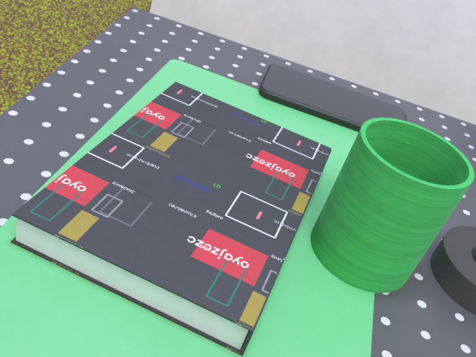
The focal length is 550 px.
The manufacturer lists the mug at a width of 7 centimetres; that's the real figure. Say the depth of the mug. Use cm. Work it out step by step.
True size = 7.0 cm (as stated)
Edges: (335, 180), (439, 232)
Size in the image = √((439 - 335)² + (232 - 180)²) = 116 px
Depth = focal length × true size / size in the image = 550 × 7.0 / 116 = 33.2 cm
